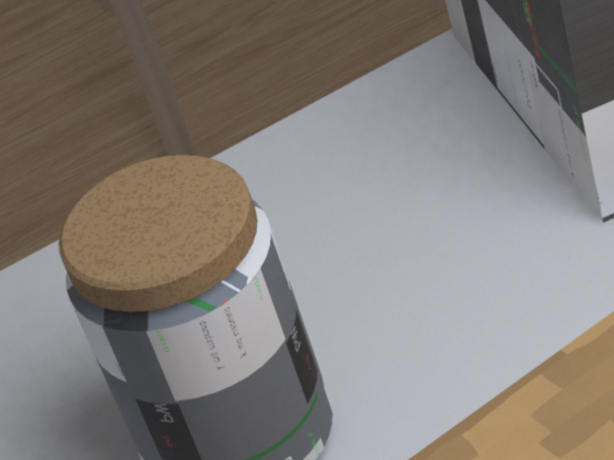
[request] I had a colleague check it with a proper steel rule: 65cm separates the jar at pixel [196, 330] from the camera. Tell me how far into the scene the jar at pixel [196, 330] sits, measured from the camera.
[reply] 65cm
